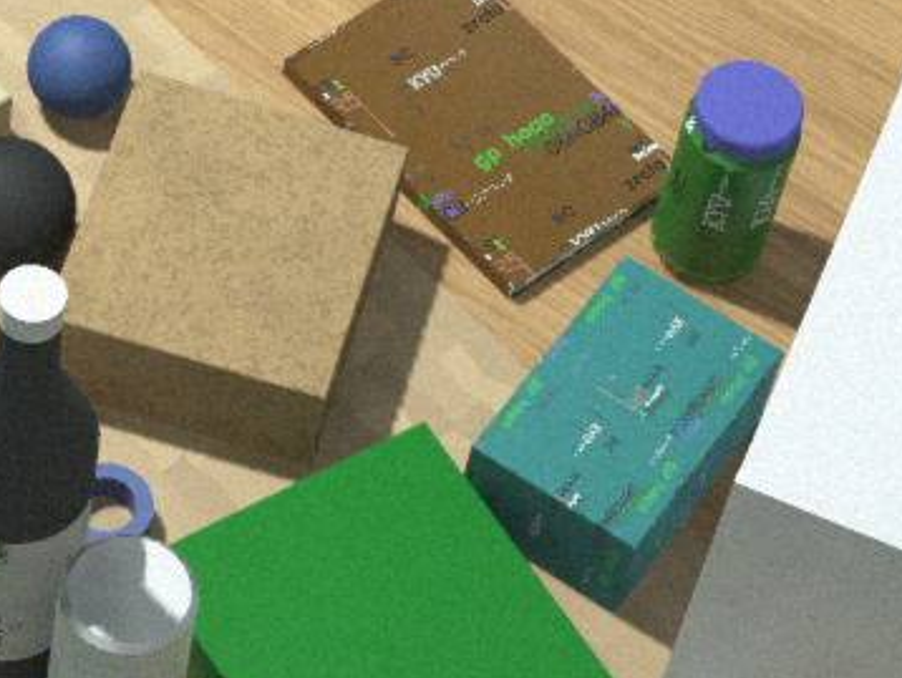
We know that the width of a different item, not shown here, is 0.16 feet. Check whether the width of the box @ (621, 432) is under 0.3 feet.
No
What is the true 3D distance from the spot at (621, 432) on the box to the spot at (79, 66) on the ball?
1.2 feet
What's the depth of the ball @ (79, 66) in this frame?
7.4 feet
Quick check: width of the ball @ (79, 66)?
0.2 feet
